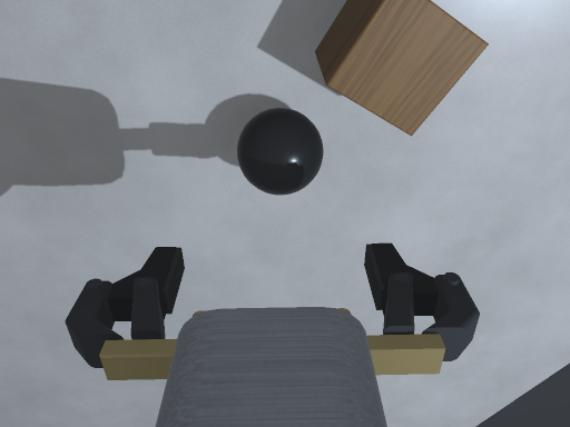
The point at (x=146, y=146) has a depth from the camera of 22.4 cm.
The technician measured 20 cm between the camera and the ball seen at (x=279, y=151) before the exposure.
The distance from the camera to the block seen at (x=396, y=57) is 17.2 cm.
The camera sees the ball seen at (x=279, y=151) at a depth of 20 cm.
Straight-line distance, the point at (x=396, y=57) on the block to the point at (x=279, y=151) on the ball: 6.2 cm.
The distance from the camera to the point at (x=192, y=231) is 27.6 cm.
